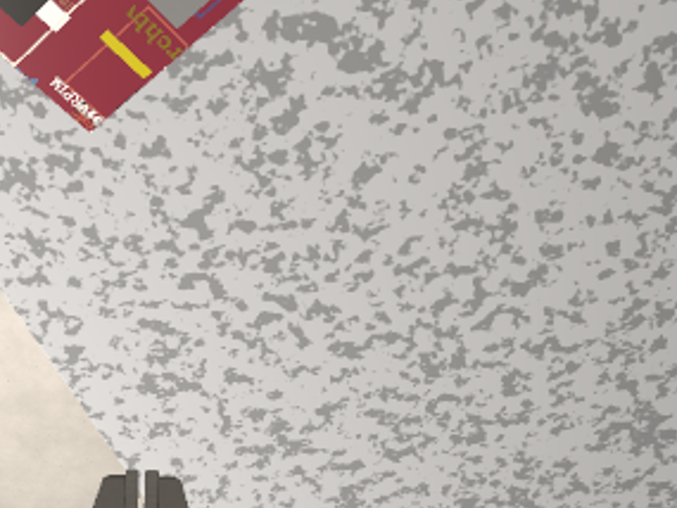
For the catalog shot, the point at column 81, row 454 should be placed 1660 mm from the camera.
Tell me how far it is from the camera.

1557 mm, roughly.

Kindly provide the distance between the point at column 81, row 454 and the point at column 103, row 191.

Around 1197 mm.

